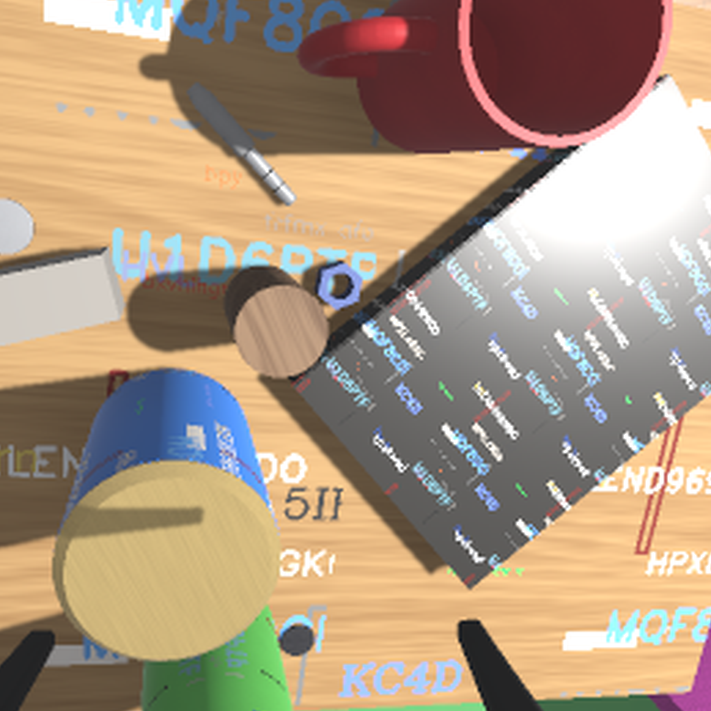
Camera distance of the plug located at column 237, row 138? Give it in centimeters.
approximately 27.7 cm
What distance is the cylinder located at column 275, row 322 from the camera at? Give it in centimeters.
approximately 25.3 cm
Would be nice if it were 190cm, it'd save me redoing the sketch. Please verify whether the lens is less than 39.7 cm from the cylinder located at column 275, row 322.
yes
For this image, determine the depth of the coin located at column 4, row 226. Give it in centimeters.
approximately 26.8 cm
